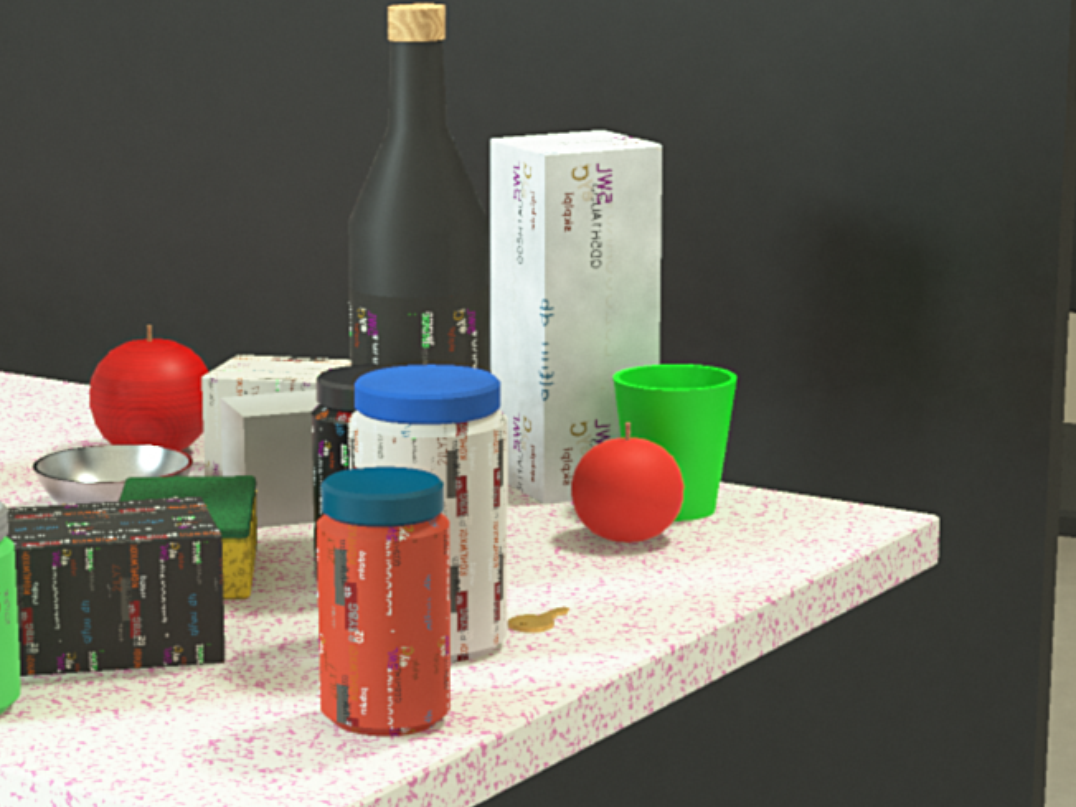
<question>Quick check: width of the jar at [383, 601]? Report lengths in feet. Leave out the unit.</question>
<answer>0.2</answer>
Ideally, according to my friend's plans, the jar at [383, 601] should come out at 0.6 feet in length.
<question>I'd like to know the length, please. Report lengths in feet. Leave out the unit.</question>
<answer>0.4</answer>
